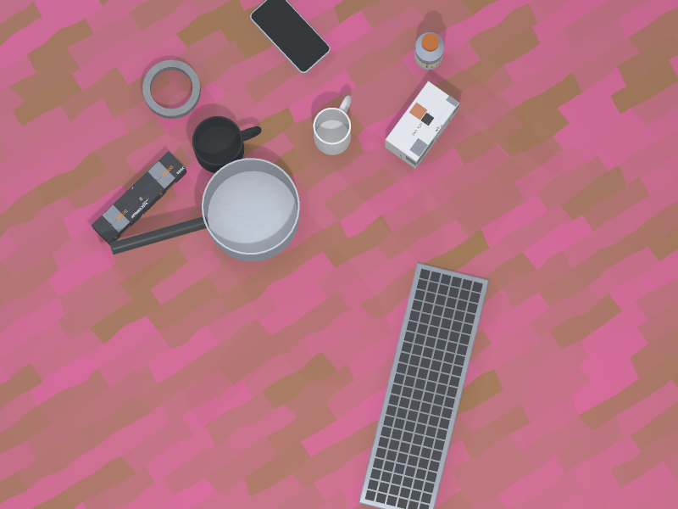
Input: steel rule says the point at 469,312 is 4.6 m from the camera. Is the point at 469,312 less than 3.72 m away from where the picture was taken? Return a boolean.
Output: False
